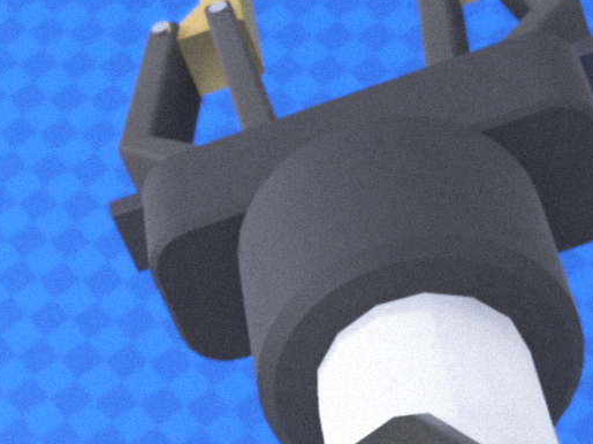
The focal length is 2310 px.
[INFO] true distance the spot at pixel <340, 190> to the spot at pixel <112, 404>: 136 cm.
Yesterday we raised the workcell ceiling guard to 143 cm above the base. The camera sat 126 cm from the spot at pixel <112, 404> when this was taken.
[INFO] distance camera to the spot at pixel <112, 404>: 126 cm.
